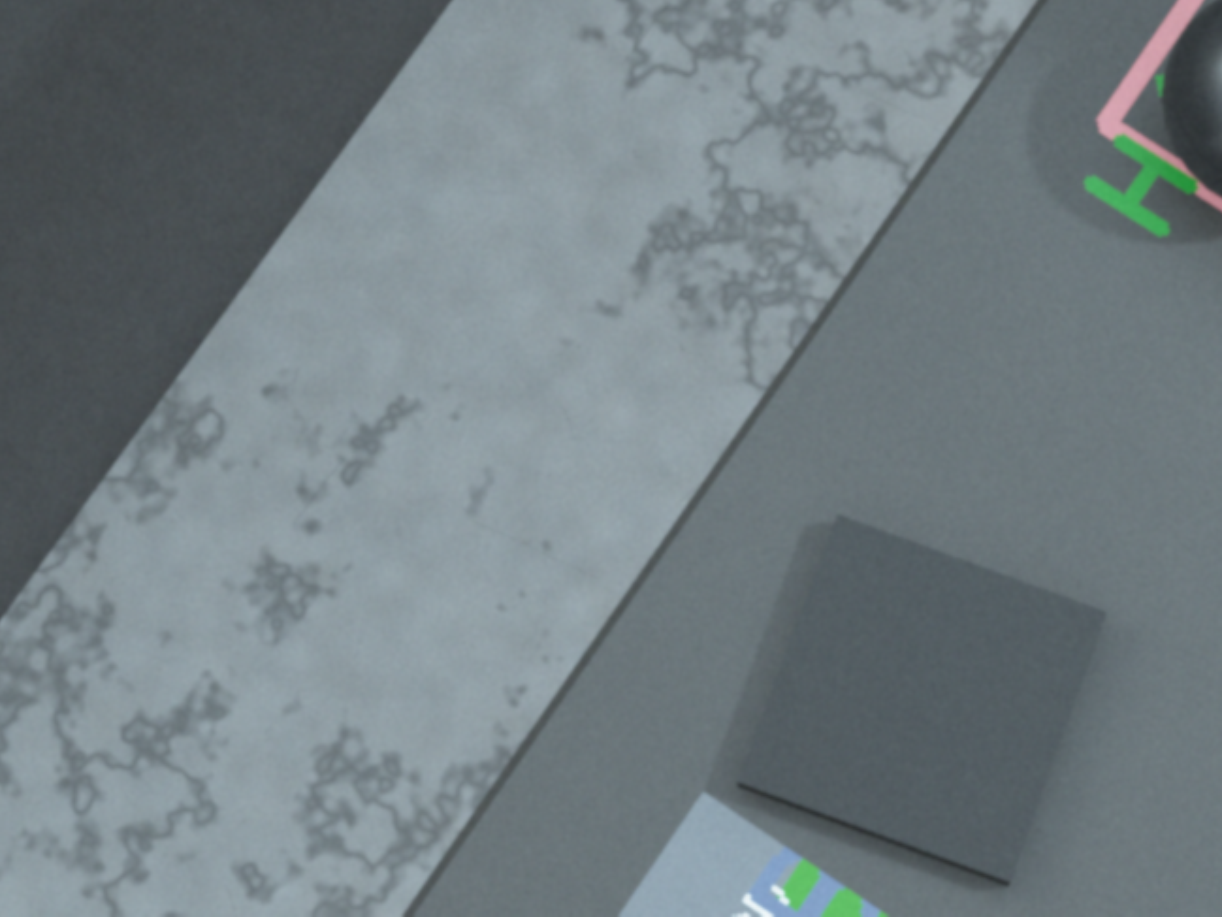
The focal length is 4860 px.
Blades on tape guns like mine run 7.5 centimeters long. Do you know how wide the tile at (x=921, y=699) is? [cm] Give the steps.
Depth ≈ 88.0 cm
Edges: (787, 651), (1057, 749)
Apparent size = sqrt((1057 - 787)^2 + (749 - 651)^2) = 287 px
Real size = depth * apparent size / focal length = 88.0 * 287 / 4860 = 5.2 cm
